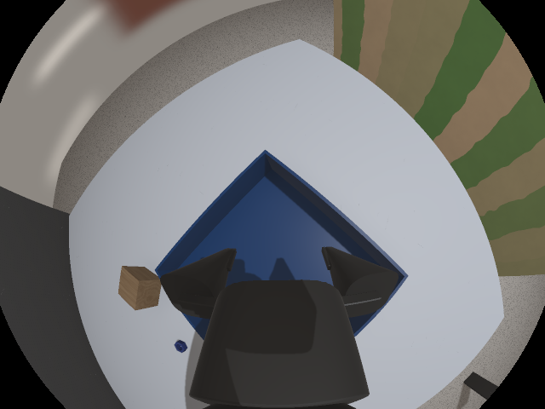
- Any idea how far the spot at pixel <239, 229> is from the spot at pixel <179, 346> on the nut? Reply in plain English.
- Roughly 23.5 cm.
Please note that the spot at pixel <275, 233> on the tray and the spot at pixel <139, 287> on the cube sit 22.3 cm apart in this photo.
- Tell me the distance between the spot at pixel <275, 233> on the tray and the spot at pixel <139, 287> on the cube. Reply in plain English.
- Straight line: 22.3 cm.
